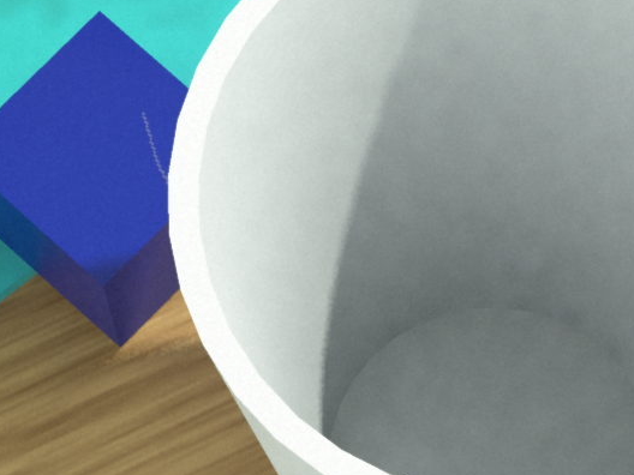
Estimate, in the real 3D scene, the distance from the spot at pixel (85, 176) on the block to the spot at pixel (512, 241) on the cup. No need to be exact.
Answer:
2 inches
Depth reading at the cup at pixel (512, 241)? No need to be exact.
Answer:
17 inches
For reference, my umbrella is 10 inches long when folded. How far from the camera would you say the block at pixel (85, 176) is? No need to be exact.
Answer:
17 inches
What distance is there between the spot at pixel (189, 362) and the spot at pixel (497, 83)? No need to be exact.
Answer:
3 inches
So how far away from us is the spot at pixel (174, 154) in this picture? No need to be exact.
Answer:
13 inches
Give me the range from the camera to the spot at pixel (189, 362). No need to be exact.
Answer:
18 inches
